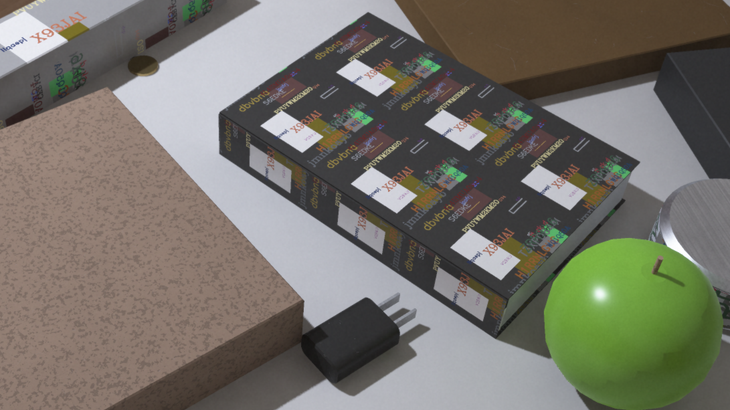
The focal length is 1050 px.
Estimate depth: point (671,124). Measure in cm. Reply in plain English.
Approximately 66.2cm.

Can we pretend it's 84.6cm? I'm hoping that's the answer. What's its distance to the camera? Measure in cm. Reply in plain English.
I'd say 66.2cm.

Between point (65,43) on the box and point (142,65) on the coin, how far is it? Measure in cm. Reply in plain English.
Roughly 5.9cm.

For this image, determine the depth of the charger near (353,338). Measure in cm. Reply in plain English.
It's about 50.8cm away.

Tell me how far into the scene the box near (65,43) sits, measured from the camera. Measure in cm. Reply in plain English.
About 60.9cm.

